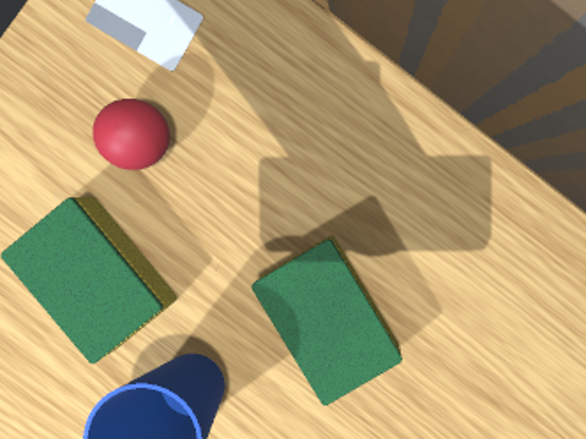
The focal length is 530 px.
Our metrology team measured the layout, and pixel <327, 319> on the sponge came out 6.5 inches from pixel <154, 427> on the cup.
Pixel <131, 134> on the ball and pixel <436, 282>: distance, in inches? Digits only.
10.6
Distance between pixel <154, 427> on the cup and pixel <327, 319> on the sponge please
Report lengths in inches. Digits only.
6.5
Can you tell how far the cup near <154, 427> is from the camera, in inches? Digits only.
17.6
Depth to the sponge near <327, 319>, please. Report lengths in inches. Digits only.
16.4
